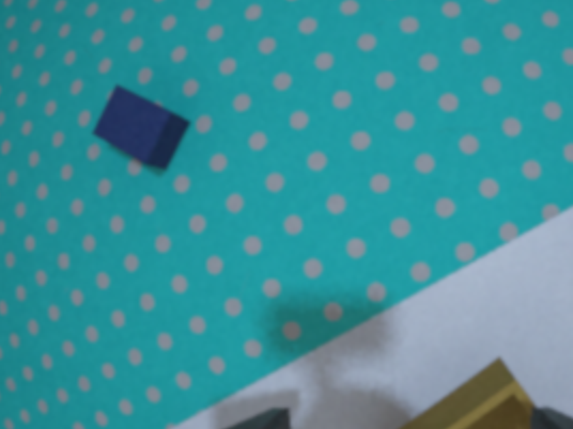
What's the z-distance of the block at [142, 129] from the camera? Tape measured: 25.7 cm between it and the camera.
The depth is 25.7 cm.
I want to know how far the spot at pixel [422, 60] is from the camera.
Depth: 24.4 cm.
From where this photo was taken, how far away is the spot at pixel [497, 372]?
Depth: 20.5 cm.
